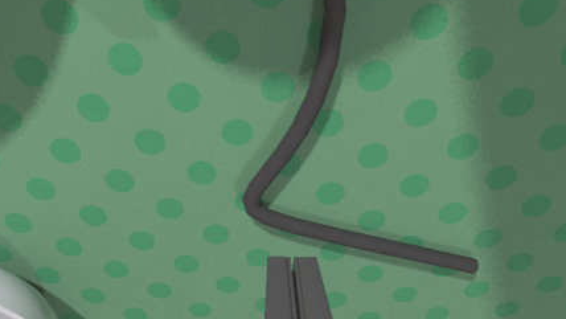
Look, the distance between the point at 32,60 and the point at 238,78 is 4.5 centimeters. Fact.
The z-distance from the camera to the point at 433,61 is 9.8 centimeters.
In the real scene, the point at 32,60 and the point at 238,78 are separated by 4.5 centimeters, point to point.
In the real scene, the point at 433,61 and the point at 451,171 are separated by 3.1 centimeters, point to point.
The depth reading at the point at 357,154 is 11 centimeters.
